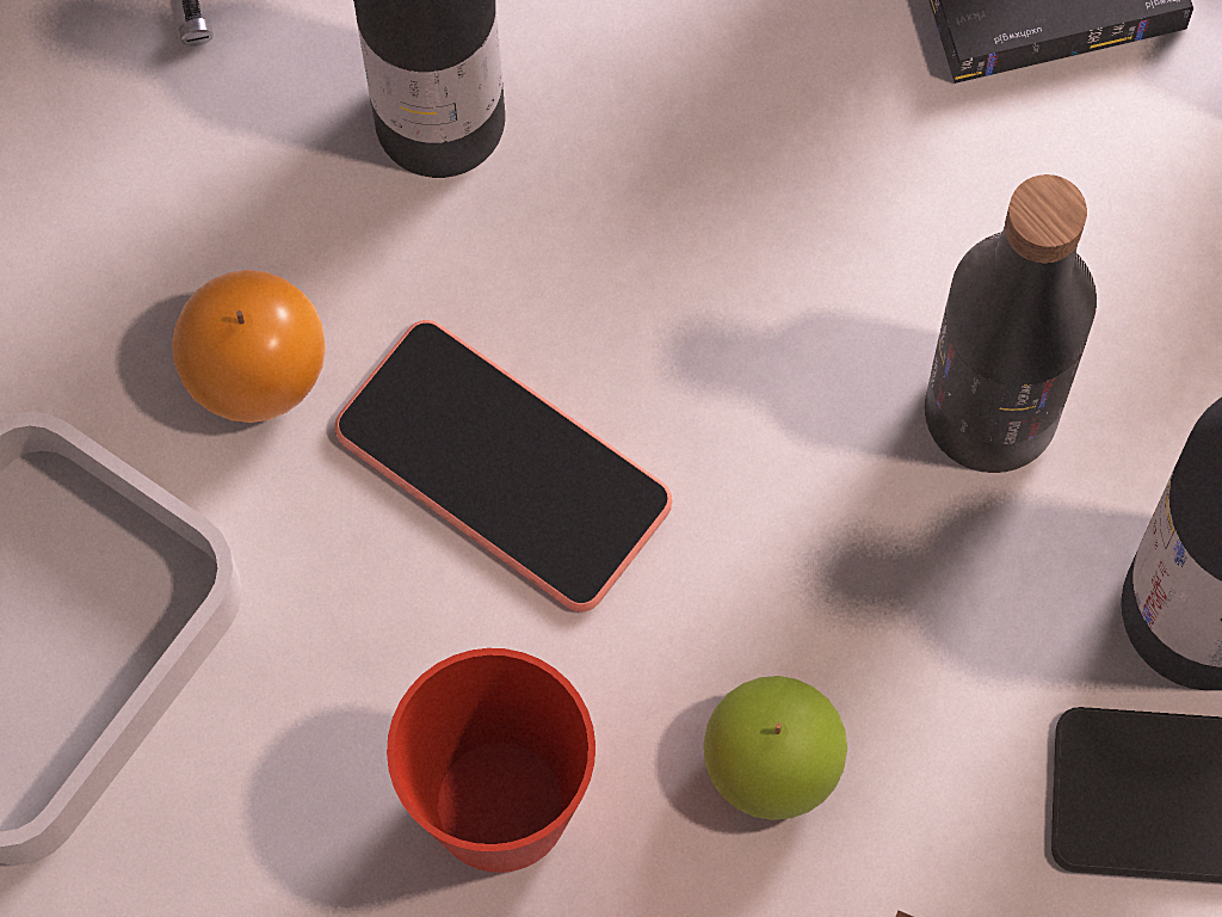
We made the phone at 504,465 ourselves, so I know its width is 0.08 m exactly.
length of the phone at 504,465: 0.17 m
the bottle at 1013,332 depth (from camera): 1.66 m
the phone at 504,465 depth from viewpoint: 1.82 m
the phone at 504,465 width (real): 0.08 m
